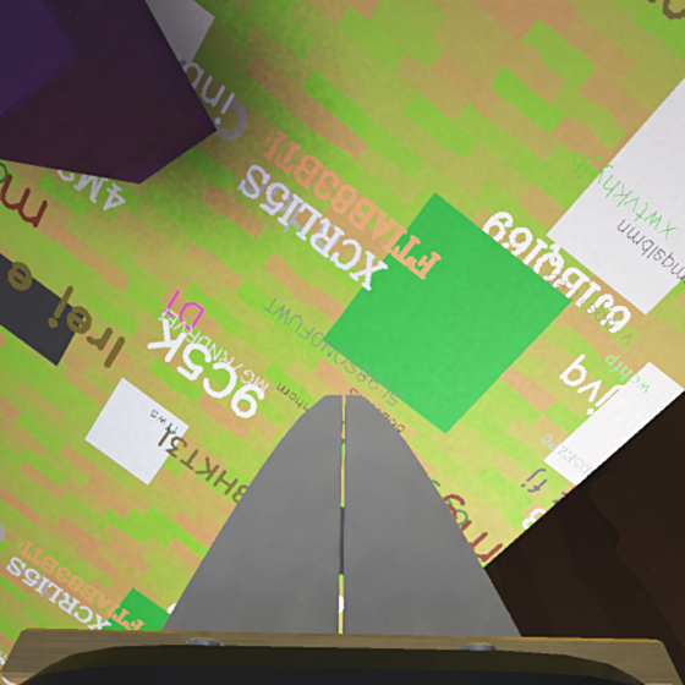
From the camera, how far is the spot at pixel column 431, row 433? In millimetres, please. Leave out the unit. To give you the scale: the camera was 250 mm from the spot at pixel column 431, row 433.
250

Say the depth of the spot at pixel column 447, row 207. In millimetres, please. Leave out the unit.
218

